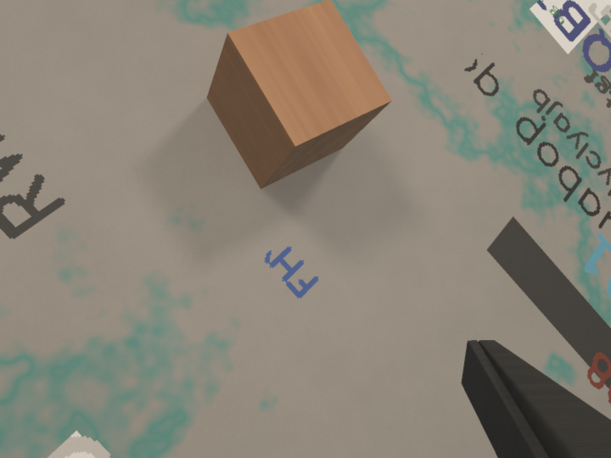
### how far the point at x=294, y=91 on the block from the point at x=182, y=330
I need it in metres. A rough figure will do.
The distance is about 0.08 m.

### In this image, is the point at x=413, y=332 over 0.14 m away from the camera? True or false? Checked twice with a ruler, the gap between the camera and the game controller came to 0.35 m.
true

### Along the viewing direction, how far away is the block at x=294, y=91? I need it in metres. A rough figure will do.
0.14 m or so.

